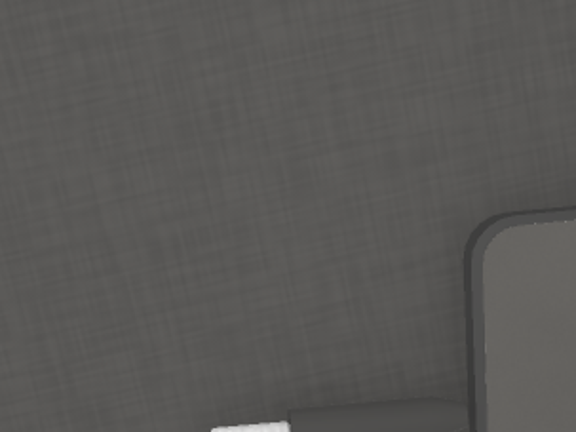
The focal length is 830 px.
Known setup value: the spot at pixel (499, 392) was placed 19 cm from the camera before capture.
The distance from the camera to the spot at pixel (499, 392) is 19 cm.
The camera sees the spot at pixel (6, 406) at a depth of 18.3 cm.
